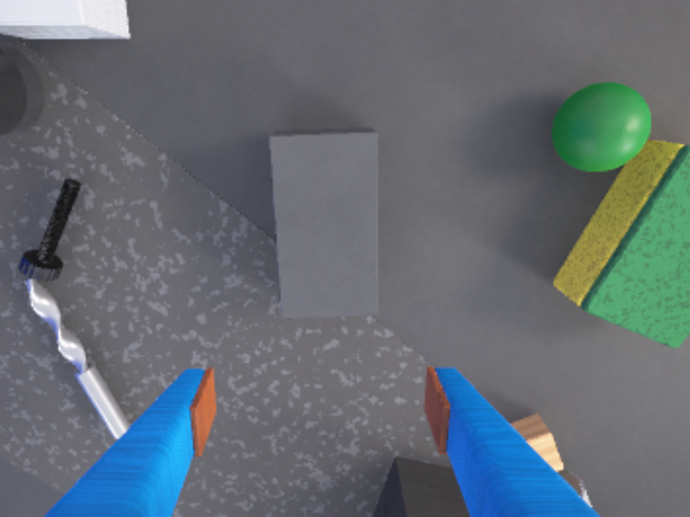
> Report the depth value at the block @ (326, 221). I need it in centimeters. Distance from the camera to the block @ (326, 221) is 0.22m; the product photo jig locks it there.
22 centimeters.
